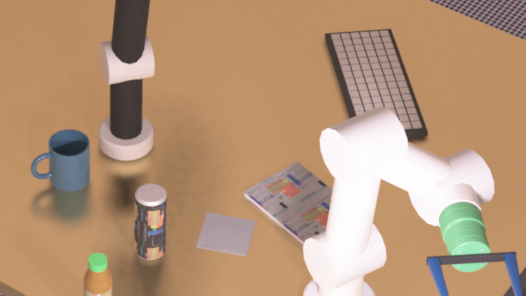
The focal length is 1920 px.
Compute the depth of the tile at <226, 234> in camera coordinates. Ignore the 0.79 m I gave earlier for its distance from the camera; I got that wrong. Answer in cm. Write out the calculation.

Actual size ~ 8.6 cm
Opposite edges: (201, 229), (250, 238)
Size in the image = sqrt((250 - 201)**2 + (238 - 229)**2) = 50 px
Depth = focal length * actual size / size in the image = 1920 * 8.6 / 50 = 330.2 cm
